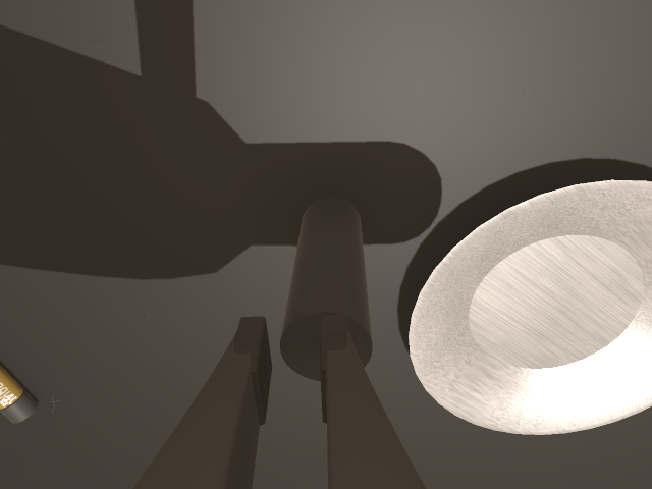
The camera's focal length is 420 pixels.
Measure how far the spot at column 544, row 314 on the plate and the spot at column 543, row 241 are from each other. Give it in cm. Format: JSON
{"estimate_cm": 4.3}
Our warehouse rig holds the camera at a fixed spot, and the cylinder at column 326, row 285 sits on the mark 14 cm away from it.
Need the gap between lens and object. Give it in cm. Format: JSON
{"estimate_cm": 14}
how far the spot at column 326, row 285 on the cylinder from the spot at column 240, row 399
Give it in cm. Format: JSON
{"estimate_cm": 5.2}
